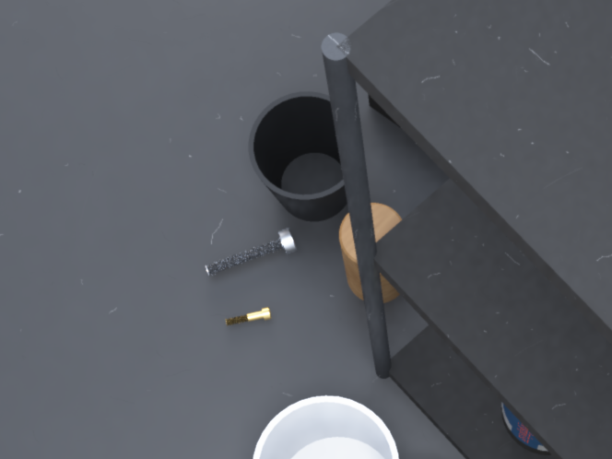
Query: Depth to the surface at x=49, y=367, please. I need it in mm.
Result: 1090 mm or so.
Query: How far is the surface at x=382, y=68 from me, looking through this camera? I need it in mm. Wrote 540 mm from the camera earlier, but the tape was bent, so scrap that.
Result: Maybe 594 mm.
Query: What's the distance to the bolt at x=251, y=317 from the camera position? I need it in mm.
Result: About 1084 mm.
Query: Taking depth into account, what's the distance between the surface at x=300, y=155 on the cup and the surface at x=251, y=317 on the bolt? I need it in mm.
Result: Roughly 109 mm.
